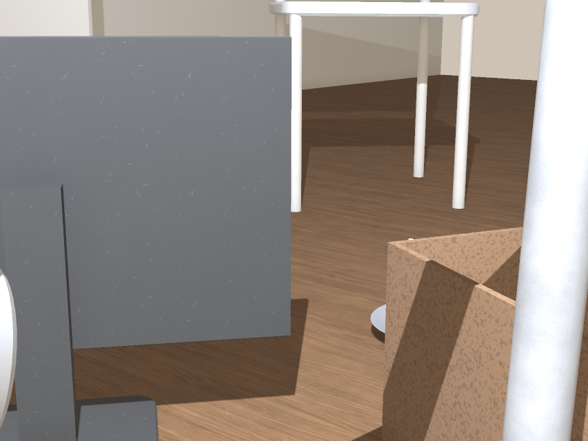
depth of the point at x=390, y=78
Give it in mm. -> 5516 mm.
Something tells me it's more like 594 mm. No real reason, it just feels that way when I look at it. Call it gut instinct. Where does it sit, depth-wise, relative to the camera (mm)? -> 5516 mm.
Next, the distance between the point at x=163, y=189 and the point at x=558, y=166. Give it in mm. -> 463 mm.
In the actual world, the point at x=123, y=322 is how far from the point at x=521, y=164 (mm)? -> 1892 mm.
